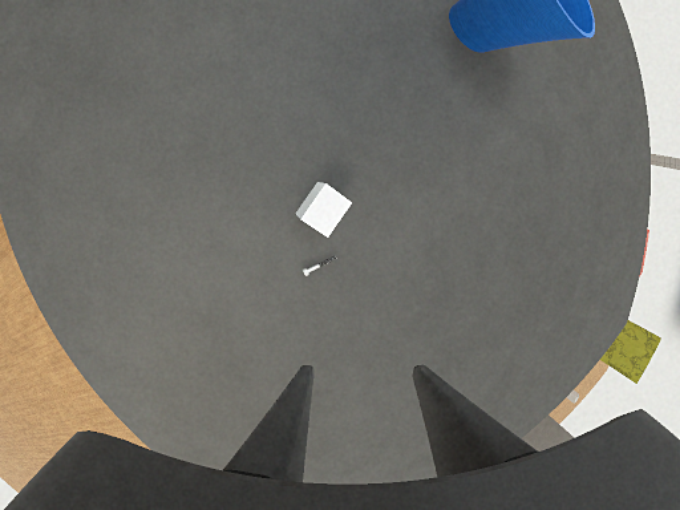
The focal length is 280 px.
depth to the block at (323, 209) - 6.4 in
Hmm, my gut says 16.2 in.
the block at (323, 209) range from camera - 6.4 in
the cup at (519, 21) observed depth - 4.4 in
